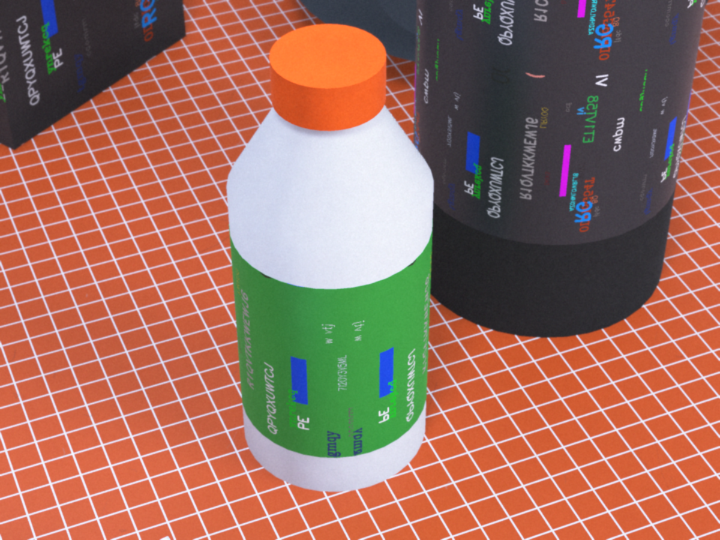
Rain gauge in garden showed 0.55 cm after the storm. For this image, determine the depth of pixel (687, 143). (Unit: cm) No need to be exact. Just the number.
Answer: 60
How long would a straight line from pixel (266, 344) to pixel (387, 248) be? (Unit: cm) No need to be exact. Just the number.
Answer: 5
